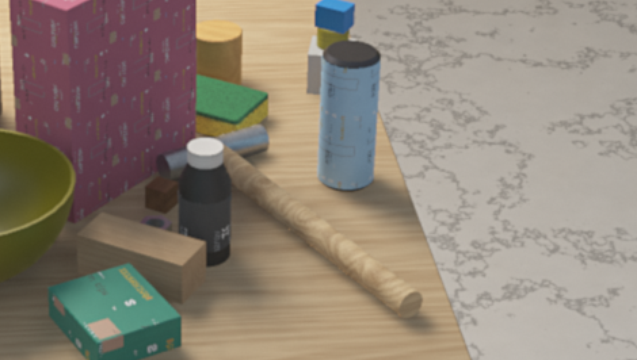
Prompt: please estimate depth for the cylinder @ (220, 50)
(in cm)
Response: 172

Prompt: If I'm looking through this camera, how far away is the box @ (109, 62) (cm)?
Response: 148

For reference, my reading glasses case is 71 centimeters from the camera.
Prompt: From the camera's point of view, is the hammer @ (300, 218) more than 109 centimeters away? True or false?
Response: True

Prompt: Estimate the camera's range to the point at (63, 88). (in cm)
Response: 145

